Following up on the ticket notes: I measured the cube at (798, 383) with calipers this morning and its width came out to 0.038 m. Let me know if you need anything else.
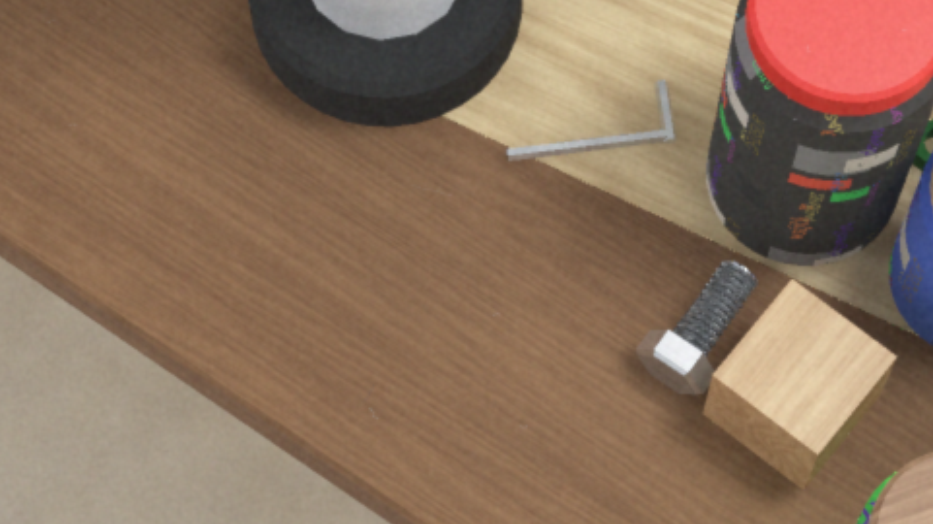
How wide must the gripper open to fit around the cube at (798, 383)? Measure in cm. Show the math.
Real span ≈ 3.8 cm (given)
There's nothing to calculate: the width is 3.8 cm.
